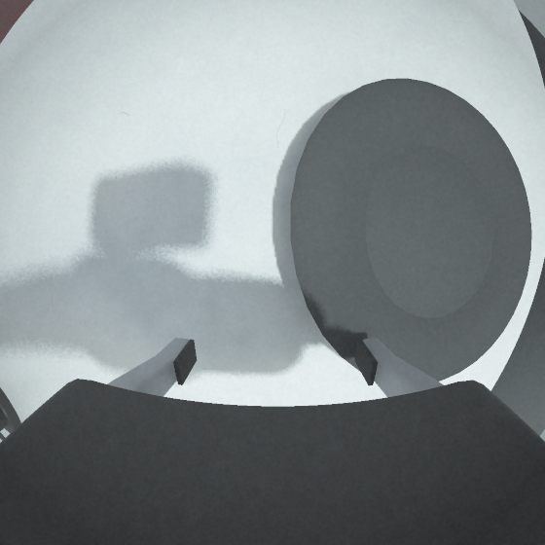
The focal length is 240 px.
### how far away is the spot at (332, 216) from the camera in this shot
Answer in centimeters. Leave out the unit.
10.8

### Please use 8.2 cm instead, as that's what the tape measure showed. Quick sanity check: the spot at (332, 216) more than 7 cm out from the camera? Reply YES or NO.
YES

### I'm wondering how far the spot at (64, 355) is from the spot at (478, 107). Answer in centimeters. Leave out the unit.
28.8

